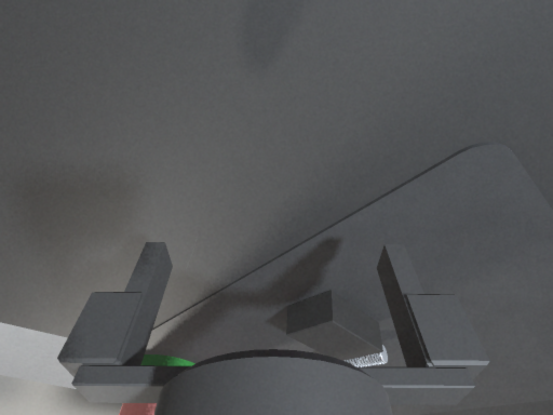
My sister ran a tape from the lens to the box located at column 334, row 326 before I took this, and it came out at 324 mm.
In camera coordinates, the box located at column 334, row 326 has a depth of 324 mm.
